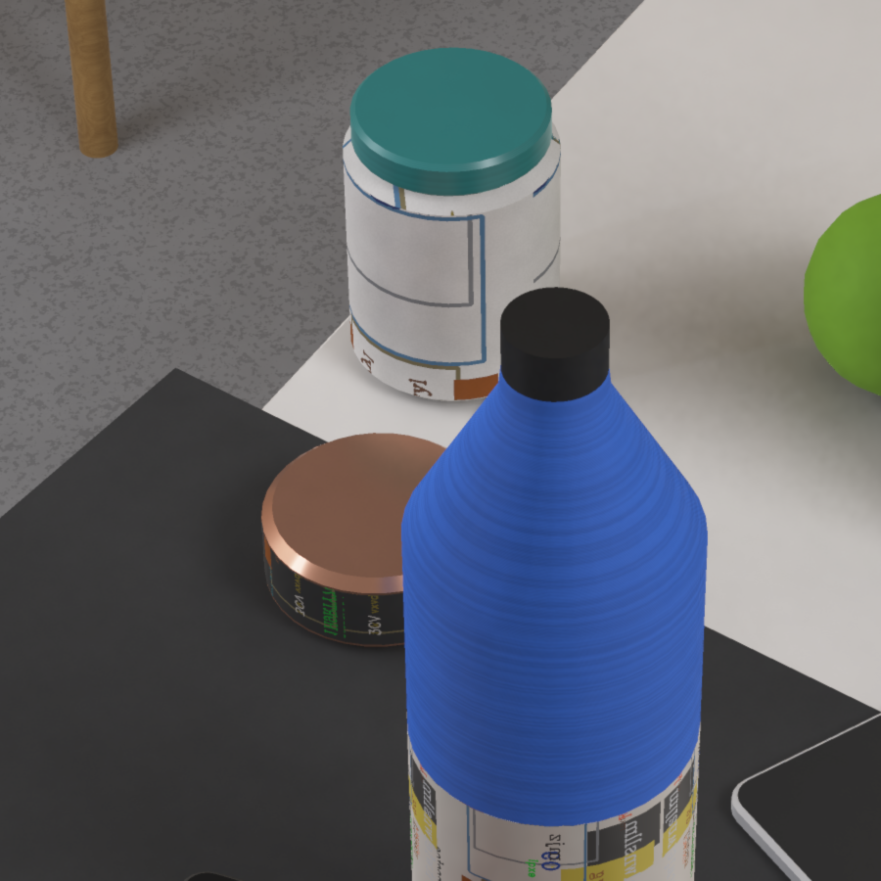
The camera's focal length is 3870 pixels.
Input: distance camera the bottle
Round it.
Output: 108 cm
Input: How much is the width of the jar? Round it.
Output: 8 cm
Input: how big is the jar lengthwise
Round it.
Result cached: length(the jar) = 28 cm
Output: 28 cm
